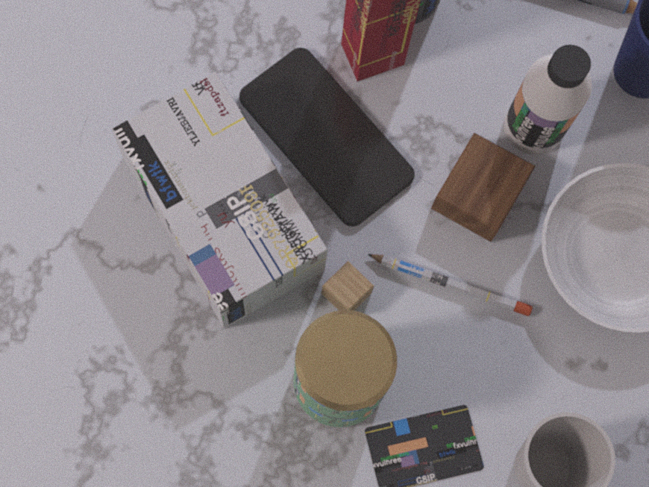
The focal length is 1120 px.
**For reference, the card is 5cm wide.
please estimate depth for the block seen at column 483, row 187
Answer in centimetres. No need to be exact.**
85cm

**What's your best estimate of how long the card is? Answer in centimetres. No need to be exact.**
8cm

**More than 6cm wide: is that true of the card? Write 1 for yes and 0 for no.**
0

